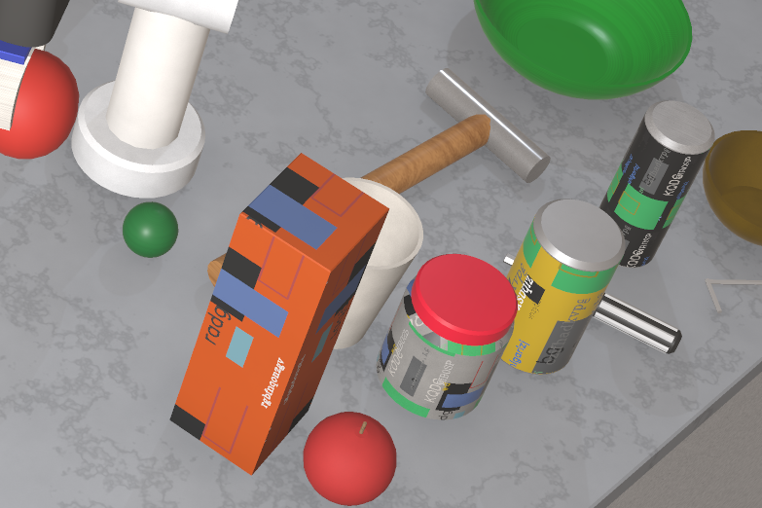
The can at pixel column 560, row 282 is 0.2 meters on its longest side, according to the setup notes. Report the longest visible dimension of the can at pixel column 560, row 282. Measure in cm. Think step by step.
Physical span ≈ 20.0 cm (from the question)
So the length is 20.0 cm.
